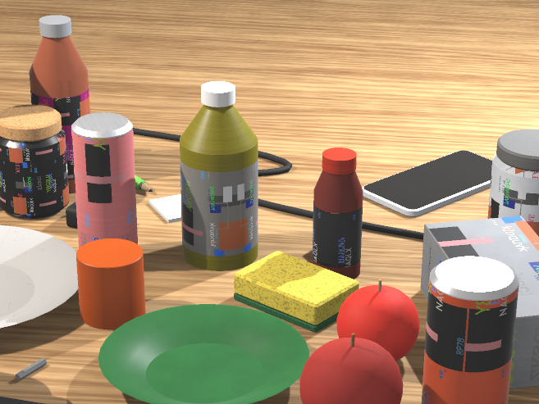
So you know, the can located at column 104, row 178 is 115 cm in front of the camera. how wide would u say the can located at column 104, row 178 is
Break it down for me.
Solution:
Depth = 115.0 cm (as stated)
Endpoints: (75, 181), (135, 177)
Apparent size = √((135 - 75)² + (181 - 177)²) = 60 px
Focal length ≈ 1500 px
Real size = depth · apparent size / focal length = 115.0 · 60 / 1500 = 4.6 cm
